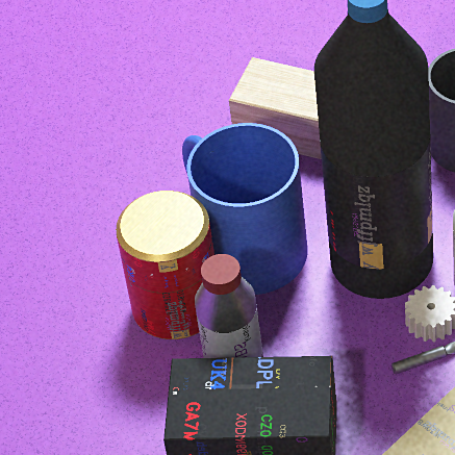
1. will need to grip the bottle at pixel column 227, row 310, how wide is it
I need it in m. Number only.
0.05
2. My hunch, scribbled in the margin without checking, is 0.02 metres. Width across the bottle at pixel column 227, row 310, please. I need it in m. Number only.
0.05
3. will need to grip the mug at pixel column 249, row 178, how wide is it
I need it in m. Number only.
0.08
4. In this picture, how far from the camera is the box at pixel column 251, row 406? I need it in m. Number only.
1.55
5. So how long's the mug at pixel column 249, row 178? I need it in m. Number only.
0.14
